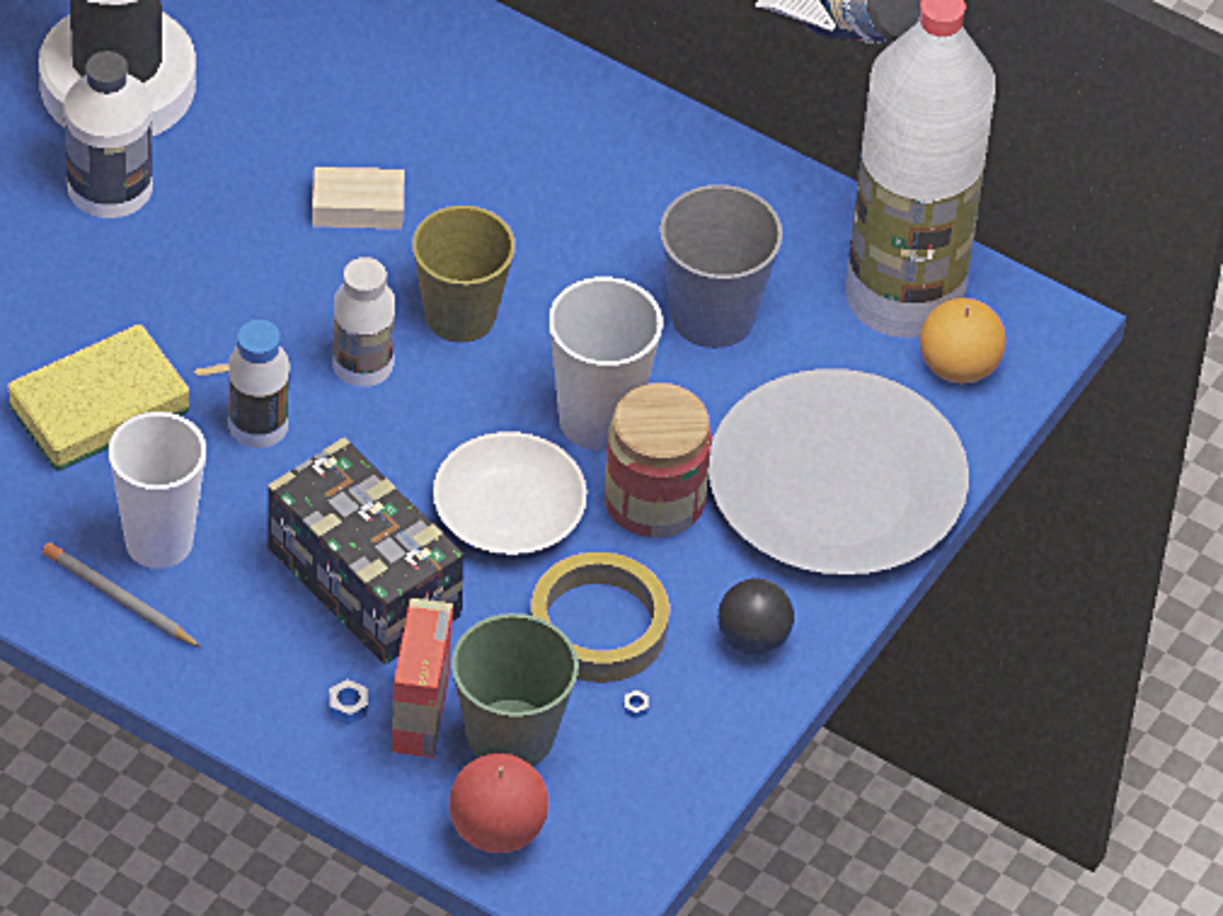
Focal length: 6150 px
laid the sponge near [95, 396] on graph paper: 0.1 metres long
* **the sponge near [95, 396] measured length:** 0.1 metres
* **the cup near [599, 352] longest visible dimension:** 0.1 metres
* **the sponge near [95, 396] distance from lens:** 3.8 metres
